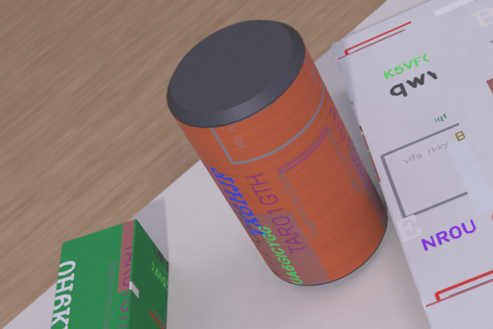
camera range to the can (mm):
464
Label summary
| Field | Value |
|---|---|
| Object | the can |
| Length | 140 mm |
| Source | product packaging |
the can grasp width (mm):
68
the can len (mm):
140
